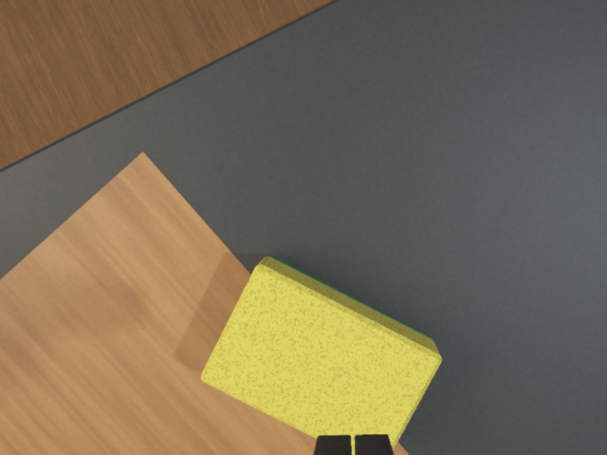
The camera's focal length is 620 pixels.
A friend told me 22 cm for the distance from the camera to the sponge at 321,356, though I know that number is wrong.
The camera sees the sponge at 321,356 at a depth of 27.2 cm.
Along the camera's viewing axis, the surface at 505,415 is 30.2 cm out.
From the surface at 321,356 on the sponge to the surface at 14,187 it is 17 cm.
